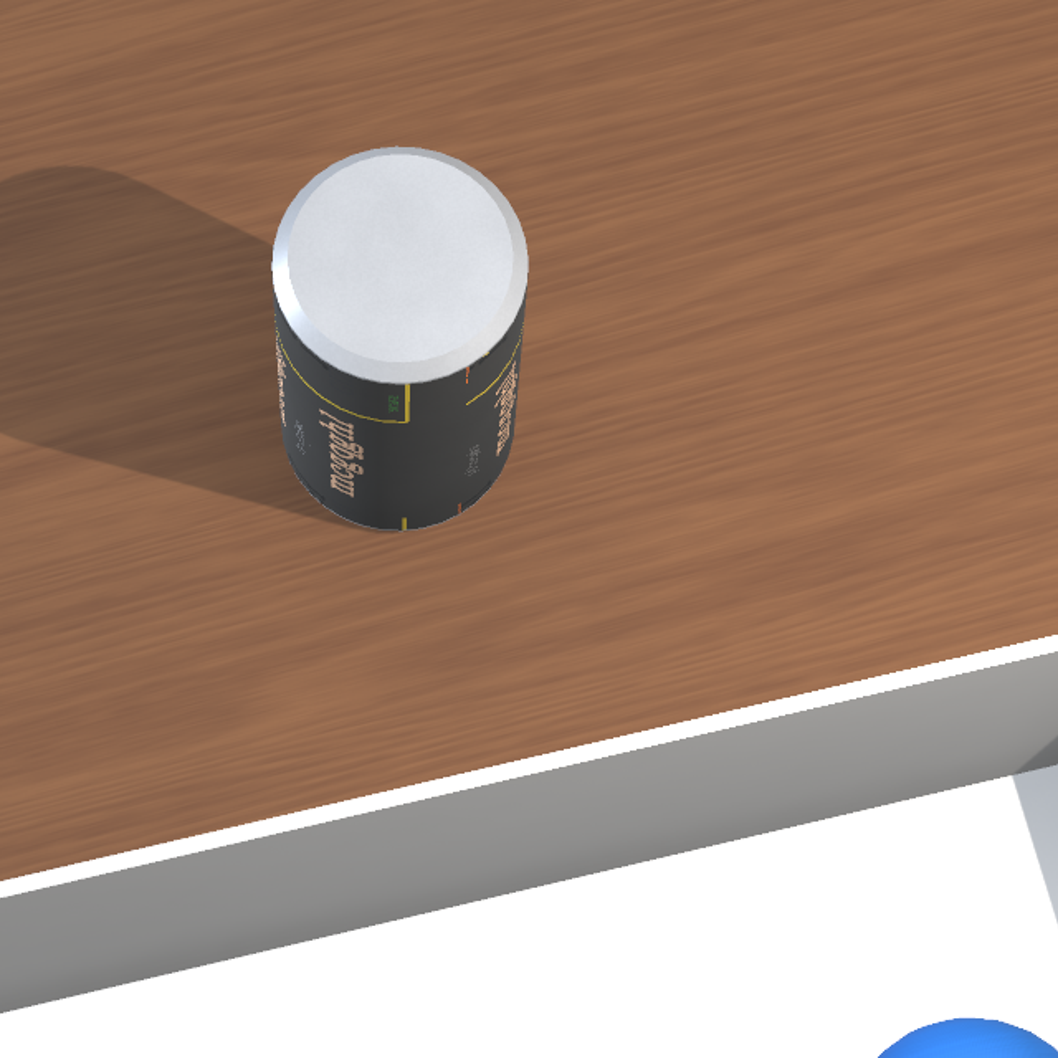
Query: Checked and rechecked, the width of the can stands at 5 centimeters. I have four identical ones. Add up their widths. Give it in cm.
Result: 20 centimeters.
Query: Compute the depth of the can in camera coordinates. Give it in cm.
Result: 82.7 centimeters.
